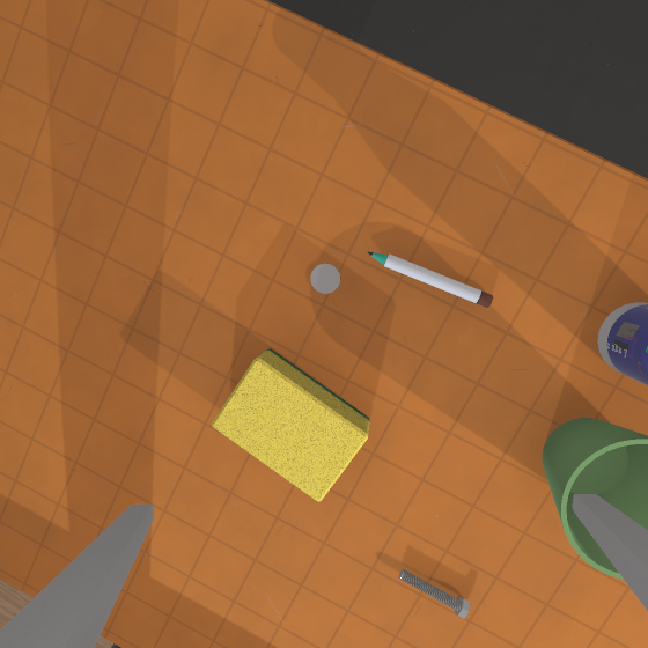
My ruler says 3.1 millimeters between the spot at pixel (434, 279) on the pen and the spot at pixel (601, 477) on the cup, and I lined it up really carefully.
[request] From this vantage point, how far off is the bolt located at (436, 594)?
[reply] 370 millimeters
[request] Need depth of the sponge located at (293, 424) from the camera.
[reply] 336 millimeters
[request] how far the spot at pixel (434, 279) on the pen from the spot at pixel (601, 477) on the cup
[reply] I think there's been a mix-up: it looks like 186 millimeters, not 3.1 millimeters.
